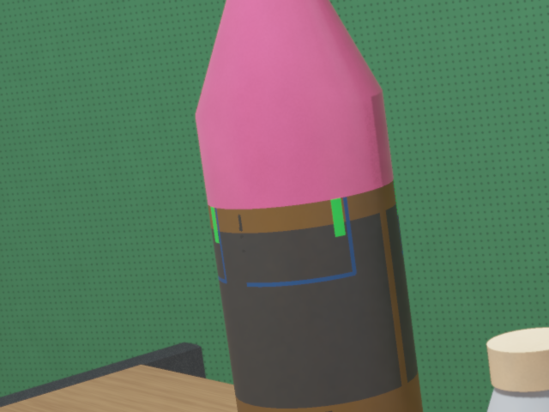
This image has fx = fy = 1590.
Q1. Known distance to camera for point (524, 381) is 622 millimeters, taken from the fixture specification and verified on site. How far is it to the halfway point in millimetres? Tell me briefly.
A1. That comes to 311 millimeters.

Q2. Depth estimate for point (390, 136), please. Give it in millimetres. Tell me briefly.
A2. The depth is 3744 millimeters.

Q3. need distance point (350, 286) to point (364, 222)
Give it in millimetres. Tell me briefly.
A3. I get 31 millimeters.

